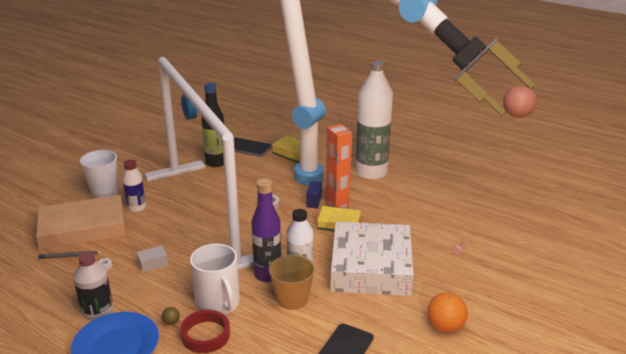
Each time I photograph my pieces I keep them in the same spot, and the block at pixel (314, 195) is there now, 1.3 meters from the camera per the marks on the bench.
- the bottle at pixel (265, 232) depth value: 1.07 meters
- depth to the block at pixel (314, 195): 1.3 meters
